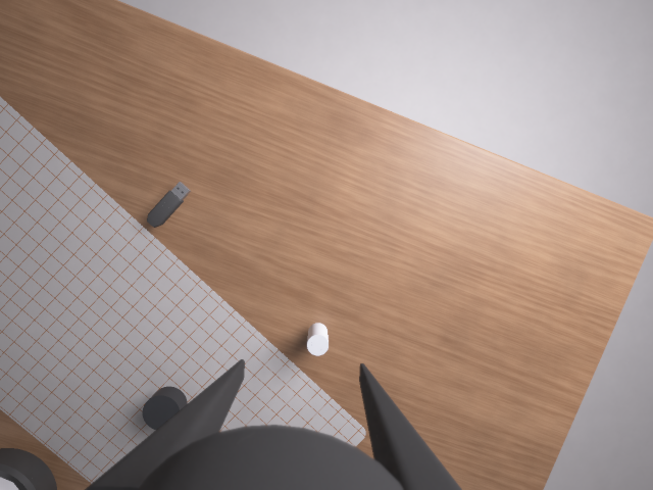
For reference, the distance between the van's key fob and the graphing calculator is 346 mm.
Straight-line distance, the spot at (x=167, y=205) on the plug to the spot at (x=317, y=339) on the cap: 182 mm.
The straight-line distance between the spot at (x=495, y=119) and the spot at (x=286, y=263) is 1252 mm.
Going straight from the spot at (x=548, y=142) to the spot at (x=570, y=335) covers 1210 mm.
